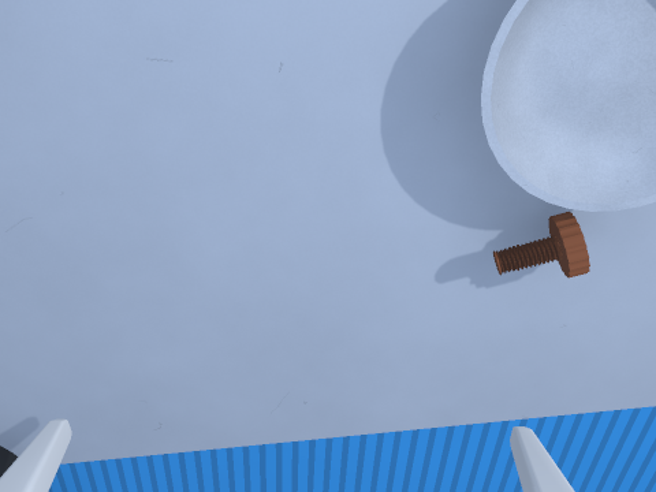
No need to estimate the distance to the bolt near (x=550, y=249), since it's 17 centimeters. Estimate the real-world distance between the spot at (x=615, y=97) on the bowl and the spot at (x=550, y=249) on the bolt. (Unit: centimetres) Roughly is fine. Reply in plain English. 4 centimeters
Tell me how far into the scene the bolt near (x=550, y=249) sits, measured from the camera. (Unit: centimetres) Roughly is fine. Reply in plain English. 17 centimeters, as you mentioned.
